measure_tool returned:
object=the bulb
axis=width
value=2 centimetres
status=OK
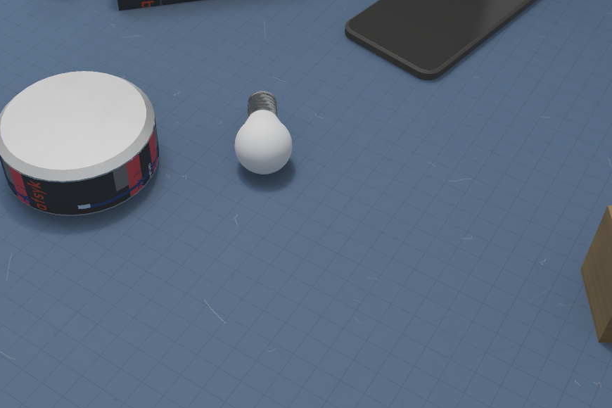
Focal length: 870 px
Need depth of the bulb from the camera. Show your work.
True size: about 2.0 cm, as given
Opposite edges: (235, 144), (283, 124)
Apparent size = sqrt((283 - 235)^2 + (144 - 124)^2) = 52 px
Distance = focal length * true size / apparent size = 870 * 2.0 / 52 = 33.5 cm
